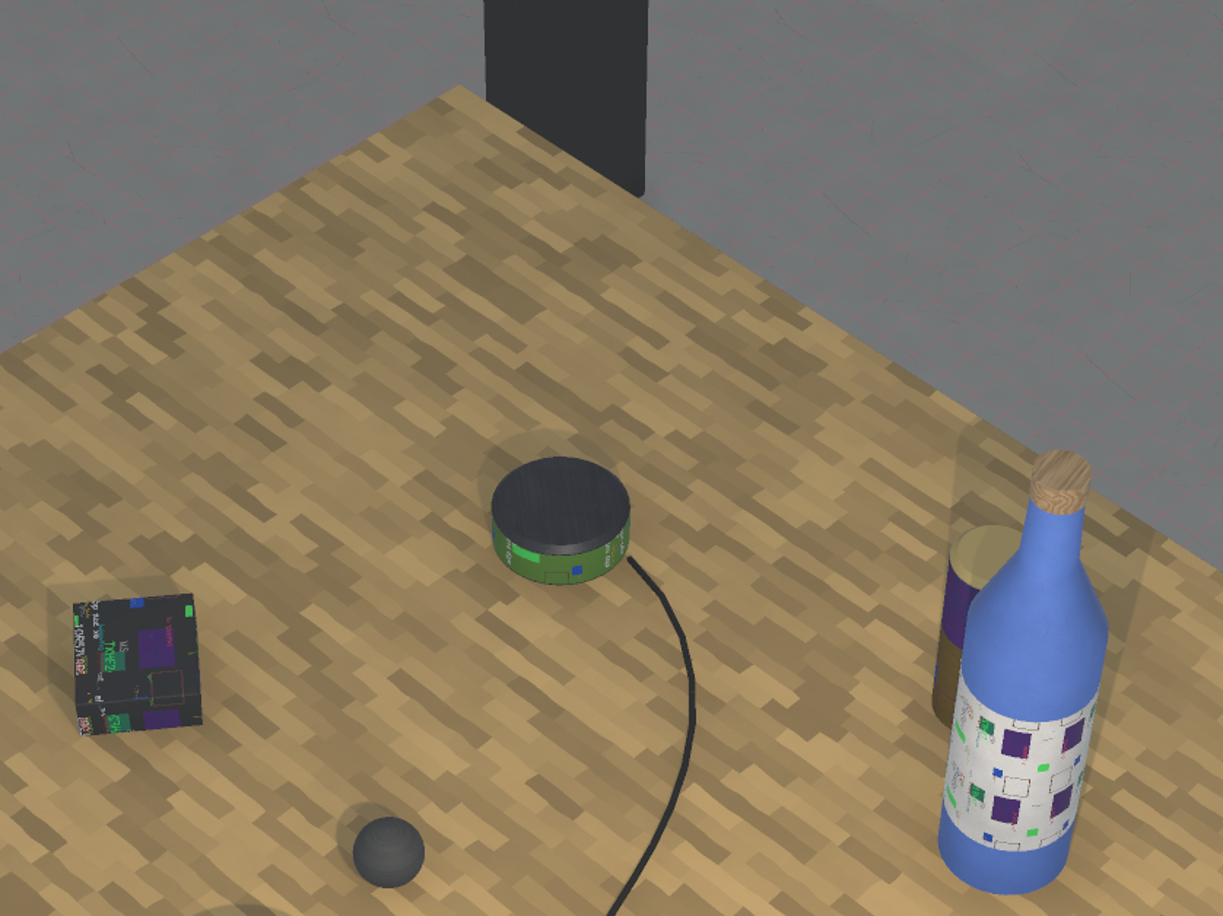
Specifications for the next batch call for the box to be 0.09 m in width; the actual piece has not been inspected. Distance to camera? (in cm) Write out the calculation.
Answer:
Actual span: about 6.9 cm
Edge pixels: (75, 670), (197, 659)
Span in pixels = sqrt((197 - 75)^2 + (670 - 659)^2) = 122 px
Focal length: about 3130 px
Depth = focal length * actual span / span in pixels = 3130 * 6.9 / 122 = 177.0 cm
